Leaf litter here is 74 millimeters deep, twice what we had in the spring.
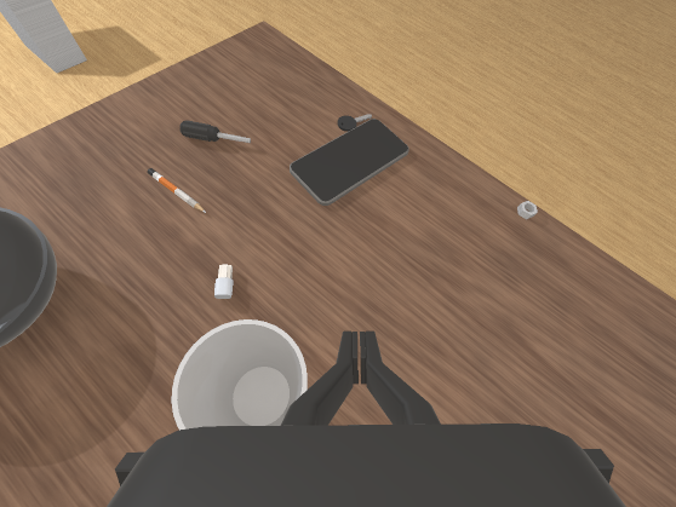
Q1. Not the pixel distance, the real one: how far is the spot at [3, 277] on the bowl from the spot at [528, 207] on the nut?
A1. 566 millimeters

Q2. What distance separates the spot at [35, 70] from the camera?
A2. 1497 millimeters

